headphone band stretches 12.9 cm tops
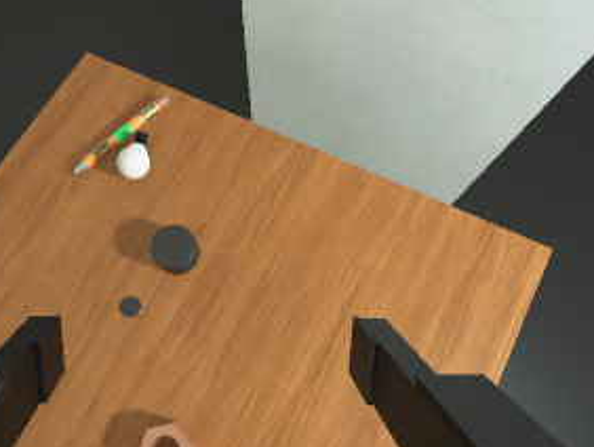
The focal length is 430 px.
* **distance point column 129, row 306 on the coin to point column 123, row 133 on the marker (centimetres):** 18
